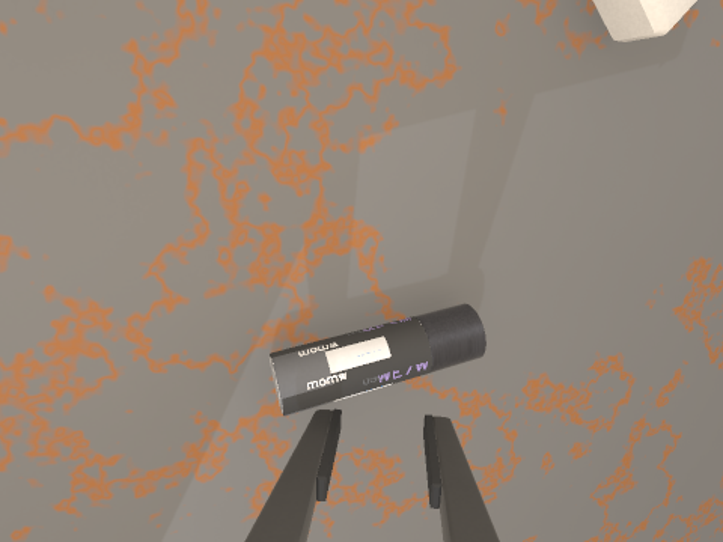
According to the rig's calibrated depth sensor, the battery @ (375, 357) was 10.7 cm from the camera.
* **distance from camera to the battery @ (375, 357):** 10.7 cm
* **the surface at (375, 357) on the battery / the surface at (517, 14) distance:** 8.5 cm
